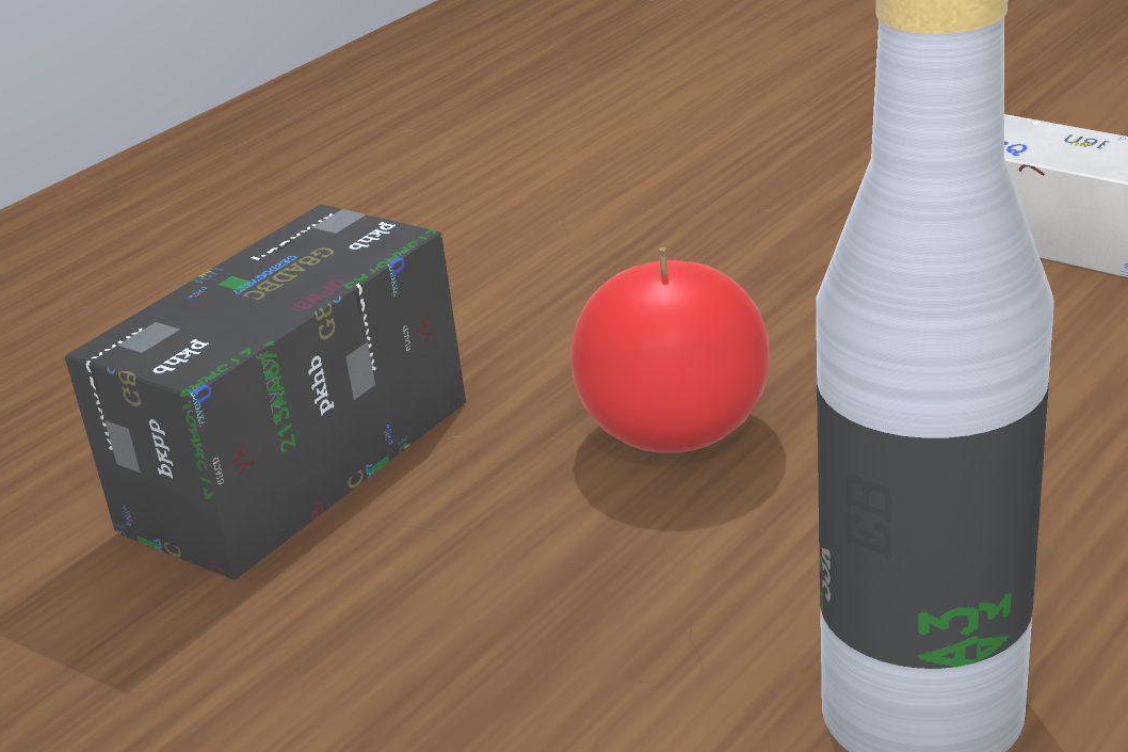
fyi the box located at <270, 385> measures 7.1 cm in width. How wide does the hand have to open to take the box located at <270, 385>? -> 7.1 cm
